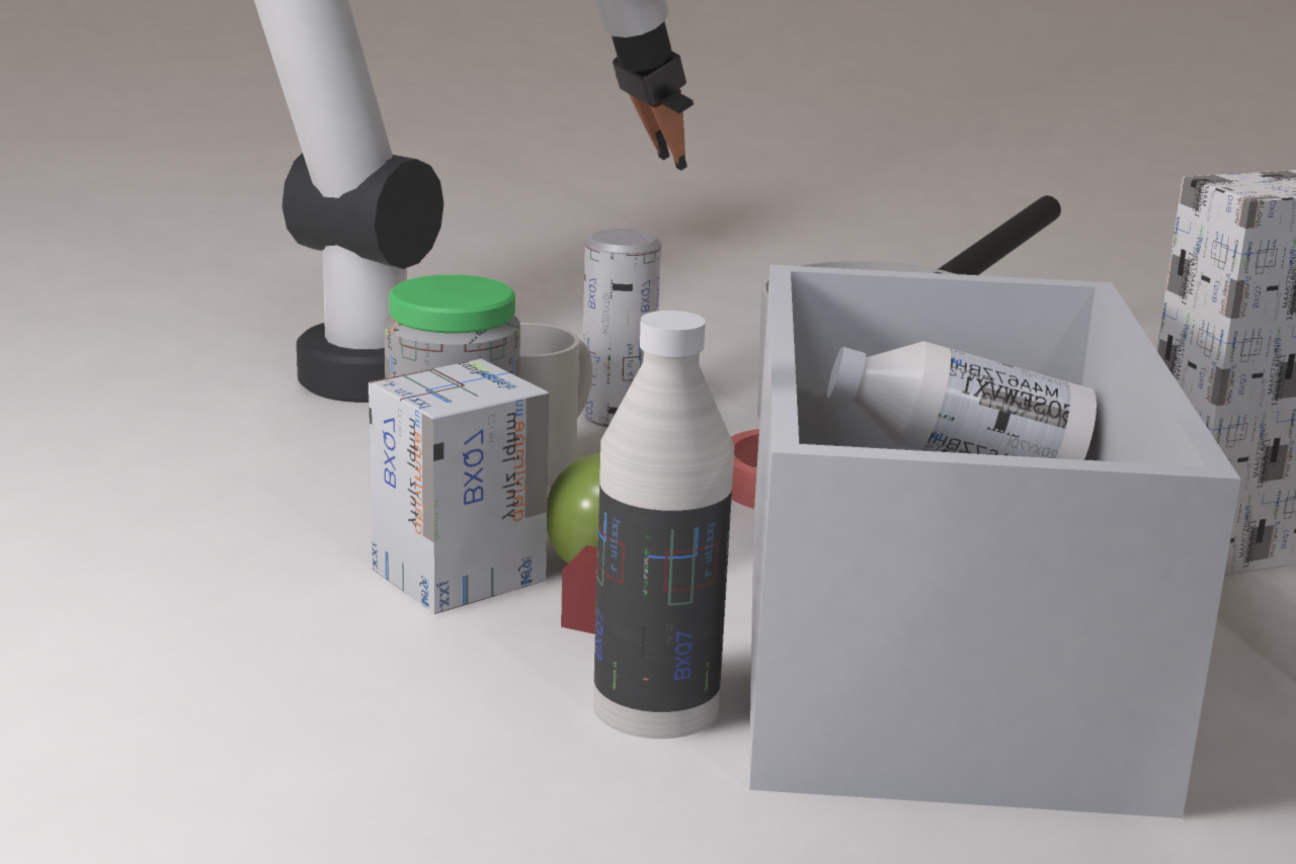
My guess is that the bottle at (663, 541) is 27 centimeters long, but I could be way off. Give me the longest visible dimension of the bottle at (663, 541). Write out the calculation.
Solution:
Distance: about 84.0 cm
Edges: (658, 737), (671, 311)
Size in pixels = sqrt((671 - 658)^2 + (737 - 311)^2) = 426 px
Focal length: about 1760 px
Physical size = distance * size in pixels / focal length = 84.0 * 426 / 1760 = 20.3 cm
